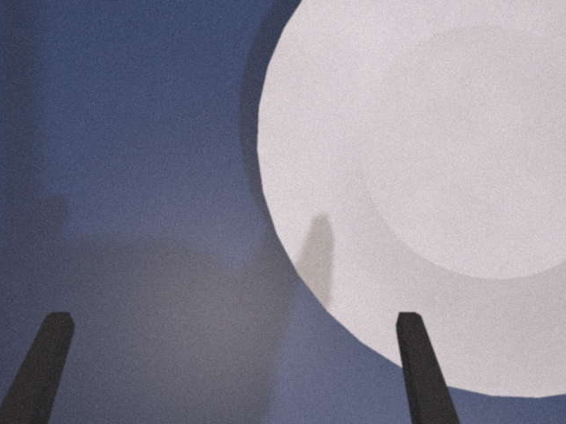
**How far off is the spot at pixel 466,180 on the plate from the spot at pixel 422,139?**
2 centimetres.

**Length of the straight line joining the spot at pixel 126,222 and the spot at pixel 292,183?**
5.8 centimetres.

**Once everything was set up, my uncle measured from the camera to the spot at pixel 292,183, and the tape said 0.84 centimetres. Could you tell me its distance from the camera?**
It looks closer to 17 centimetres, so I'd double-check that 0.84 centimetres.

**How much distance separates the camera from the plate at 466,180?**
18.4 centimetres.

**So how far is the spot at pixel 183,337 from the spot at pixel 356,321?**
5.7 centimetres.

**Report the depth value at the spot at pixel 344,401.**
17.8 centimetres.

